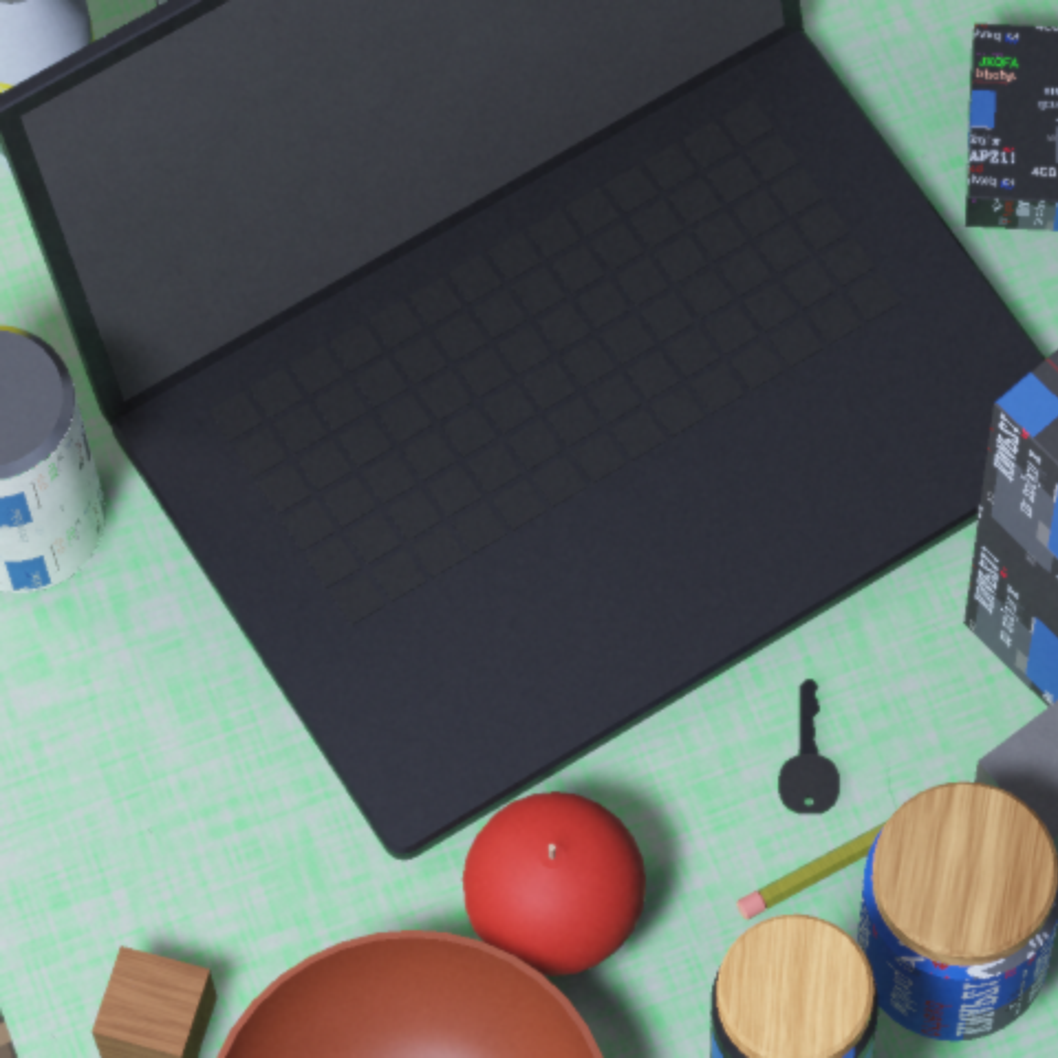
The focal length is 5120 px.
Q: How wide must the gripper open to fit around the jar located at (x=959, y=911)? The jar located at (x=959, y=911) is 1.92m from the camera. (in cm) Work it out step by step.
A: Distance from the camera: about 192.0 cm, as given
Endpoints: (863, 901), (1056, 921)
Size in pixels = sqrt((1056 - 863)^2 + (921 - 901)^2) = 194 px
Real size = distance from the camera * size in pixels / focal length = 192.0 * 194 / 5120 = 7.3 cm
